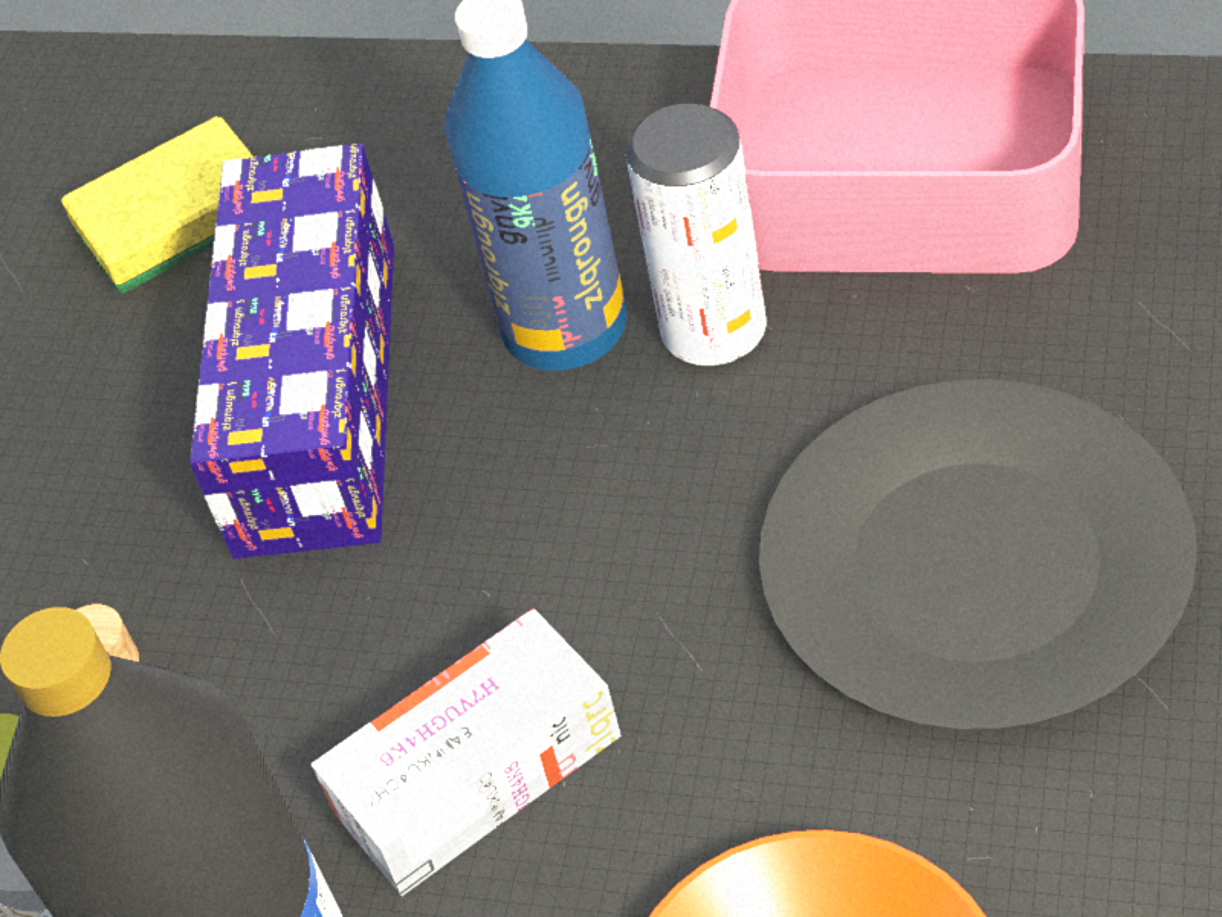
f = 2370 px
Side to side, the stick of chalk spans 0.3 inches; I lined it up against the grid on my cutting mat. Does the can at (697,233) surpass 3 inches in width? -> nope
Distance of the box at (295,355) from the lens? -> 44 inches
